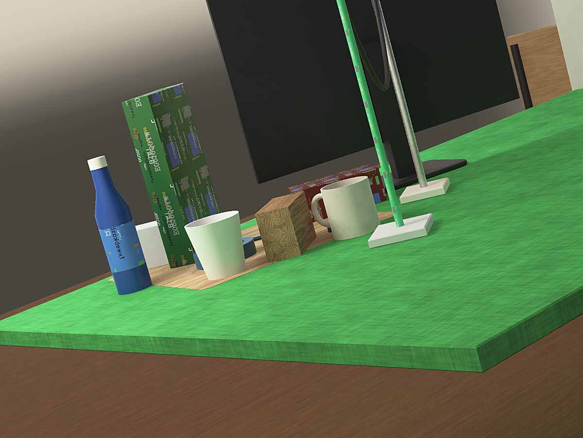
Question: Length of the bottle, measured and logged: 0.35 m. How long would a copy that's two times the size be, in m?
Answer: 0.7 m.

